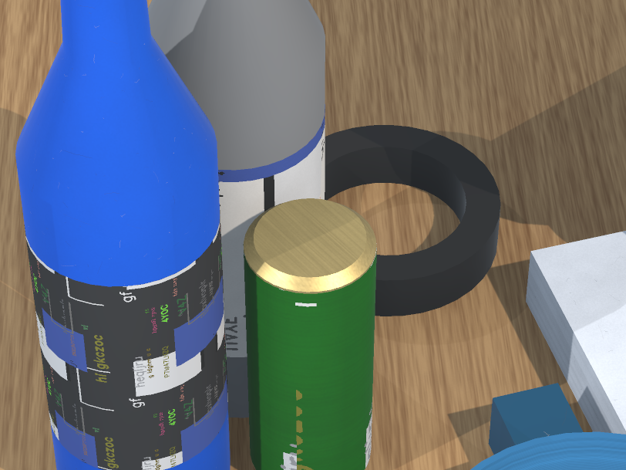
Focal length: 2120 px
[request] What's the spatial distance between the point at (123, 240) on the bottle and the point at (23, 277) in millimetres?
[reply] approx 242 mm
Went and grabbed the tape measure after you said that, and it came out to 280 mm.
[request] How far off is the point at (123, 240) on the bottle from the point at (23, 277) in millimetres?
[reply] I'll go with the given 280 mm.
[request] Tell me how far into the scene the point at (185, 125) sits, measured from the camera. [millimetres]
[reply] That's 901 mm.
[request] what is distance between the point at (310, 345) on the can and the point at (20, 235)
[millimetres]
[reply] 278 mm
